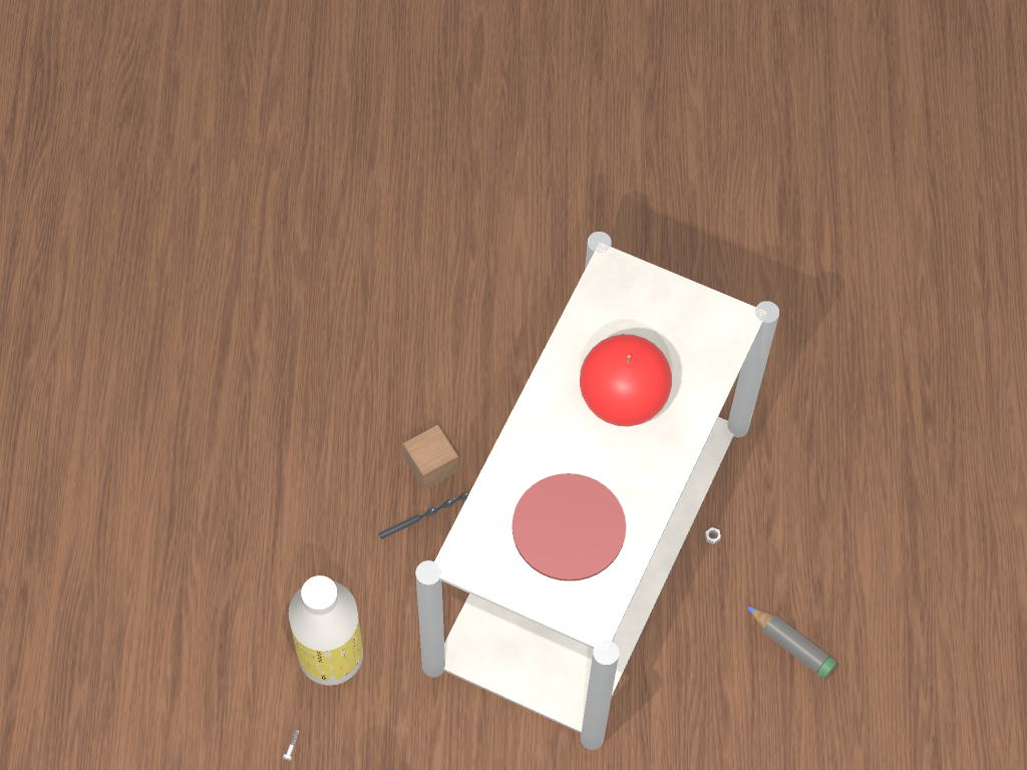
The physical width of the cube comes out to 0.04 m.
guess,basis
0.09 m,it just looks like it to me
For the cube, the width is 0.04 m.
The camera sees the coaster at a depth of 1.84 m.
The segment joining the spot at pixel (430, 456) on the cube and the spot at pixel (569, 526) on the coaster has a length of 0.28 m.
